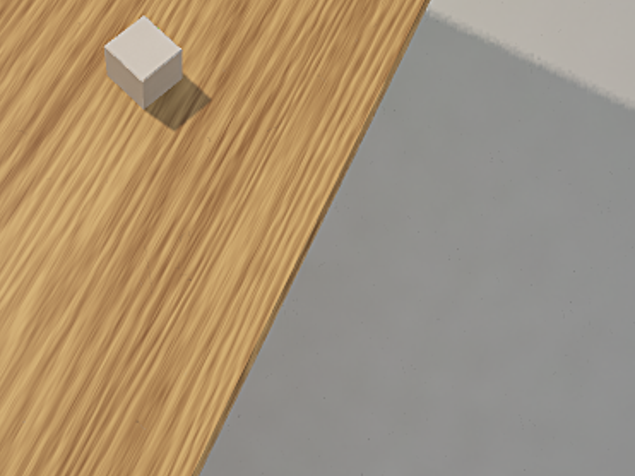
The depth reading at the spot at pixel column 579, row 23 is 1539 mm.
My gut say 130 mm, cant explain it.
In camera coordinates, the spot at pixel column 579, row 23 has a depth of 1539 mm.
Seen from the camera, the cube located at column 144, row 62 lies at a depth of 448 mm.
